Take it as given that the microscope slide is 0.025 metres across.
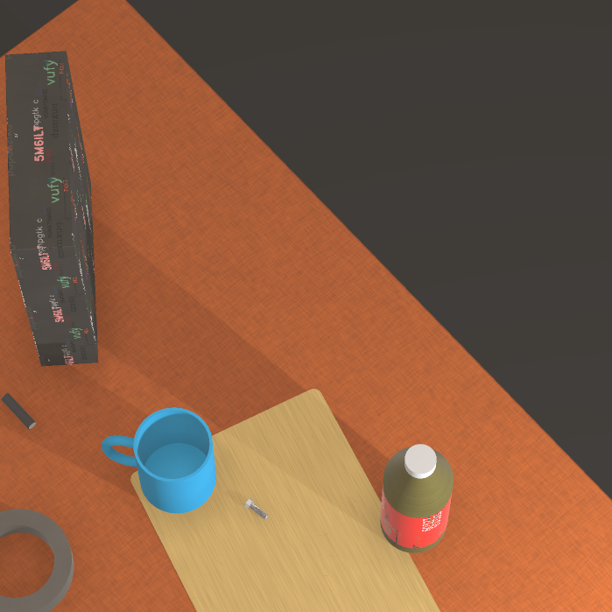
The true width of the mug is 0.1 metres.
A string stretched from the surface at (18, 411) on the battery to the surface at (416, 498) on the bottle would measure 0.45 metres.
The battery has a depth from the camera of 2.55 metres.
